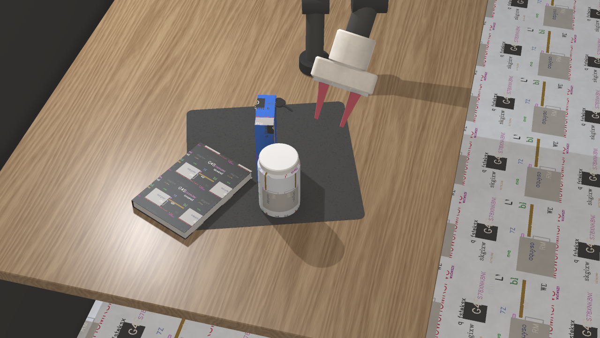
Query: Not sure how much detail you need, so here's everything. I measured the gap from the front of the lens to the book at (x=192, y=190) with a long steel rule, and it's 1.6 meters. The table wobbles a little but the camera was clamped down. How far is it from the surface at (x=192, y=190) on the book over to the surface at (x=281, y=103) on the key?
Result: 0.29 meters
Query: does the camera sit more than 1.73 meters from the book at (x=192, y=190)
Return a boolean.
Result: False
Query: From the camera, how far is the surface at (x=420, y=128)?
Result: 1.74 meters
